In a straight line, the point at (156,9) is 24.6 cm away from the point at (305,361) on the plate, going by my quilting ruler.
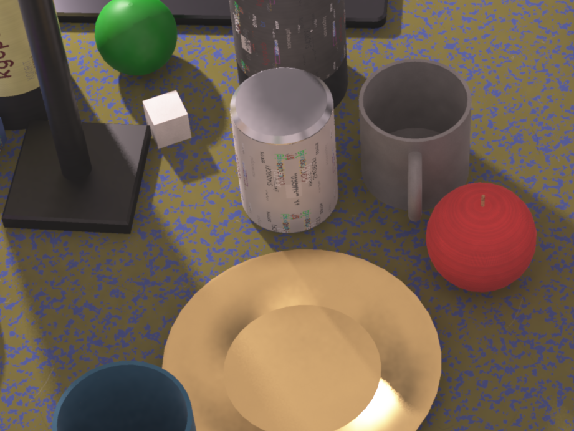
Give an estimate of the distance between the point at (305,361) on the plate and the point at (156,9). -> 24.6 cm
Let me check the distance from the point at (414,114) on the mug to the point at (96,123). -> roughly 18.8 cm
